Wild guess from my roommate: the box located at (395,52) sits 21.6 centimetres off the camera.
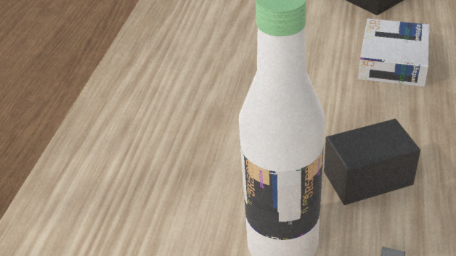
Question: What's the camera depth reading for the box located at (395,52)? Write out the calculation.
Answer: Real size ≈ 7.3 cm
Opposite edges: (361, 48), (428, 55)
Size in pixels = √((428 − 361)² + (55 − 48)²) = 67 px
Focal length ≈ 590 px
Depth = focal length × real size / size in pixels = 590 × 7.3 / 67 = 64.3 cm
